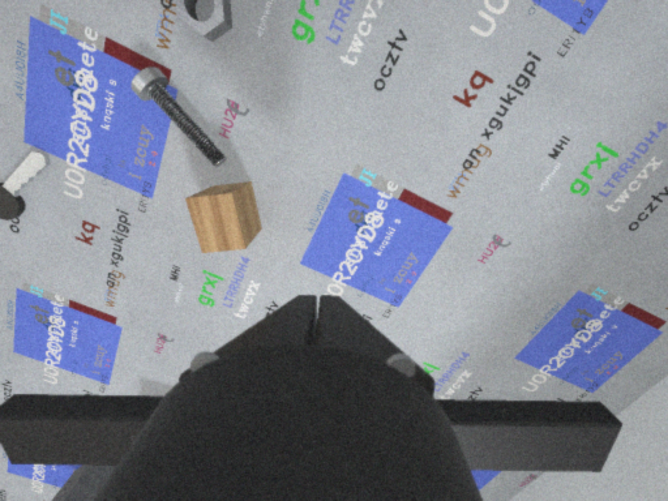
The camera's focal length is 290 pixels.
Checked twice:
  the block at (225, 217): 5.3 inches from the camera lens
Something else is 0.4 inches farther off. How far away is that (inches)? 5.7 inches
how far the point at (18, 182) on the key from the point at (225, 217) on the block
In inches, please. About 4.9 inches
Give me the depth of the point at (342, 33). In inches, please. About 5.2 inches
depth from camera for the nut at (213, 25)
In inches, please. About 4.8 inches
